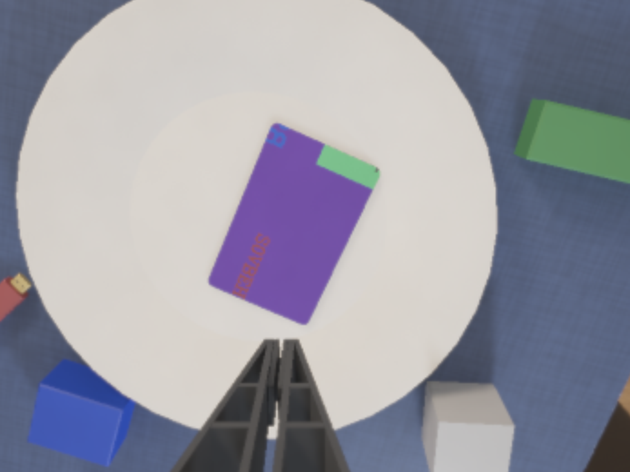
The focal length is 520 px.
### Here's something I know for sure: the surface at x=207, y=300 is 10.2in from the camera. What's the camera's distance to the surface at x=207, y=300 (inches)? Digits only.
10.2

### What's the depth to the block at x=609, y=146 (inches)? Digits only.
8.5

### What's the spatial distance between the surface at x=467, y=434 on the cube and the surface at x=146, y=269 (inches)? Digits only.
6.7

